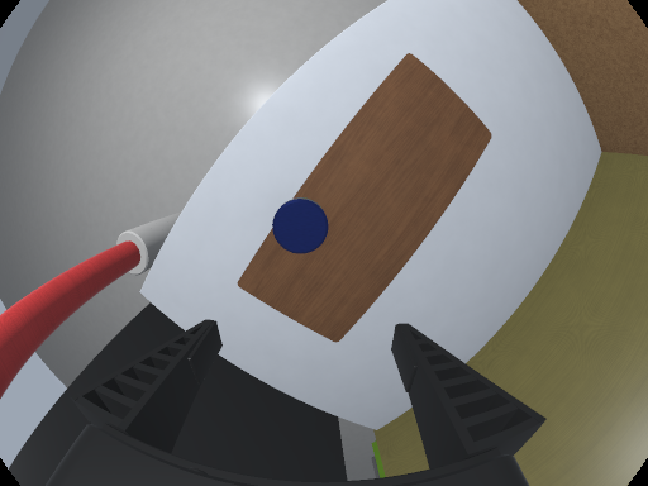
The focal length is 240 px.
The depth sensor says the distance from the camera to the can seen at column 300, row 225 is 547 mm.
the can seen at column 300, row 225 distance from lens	547 mm
